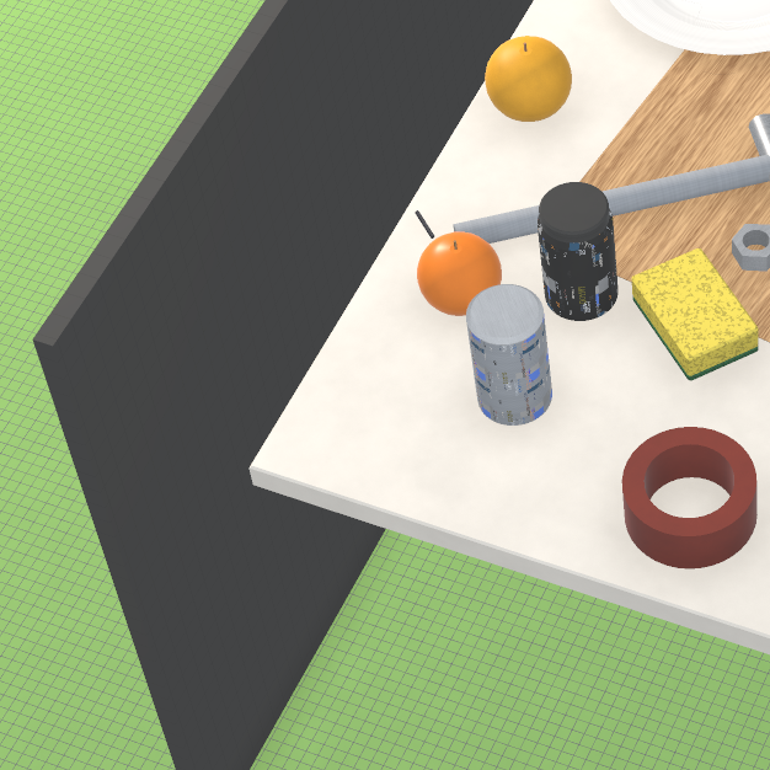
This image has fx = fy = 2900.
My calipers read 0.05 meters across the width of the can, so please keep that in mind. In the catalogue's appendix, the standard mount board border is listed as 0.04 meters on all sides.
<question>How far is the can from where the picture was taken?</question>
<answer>1.92 meters</answer>
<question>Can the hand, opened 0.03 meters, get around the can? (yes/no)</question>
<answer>No</answer>
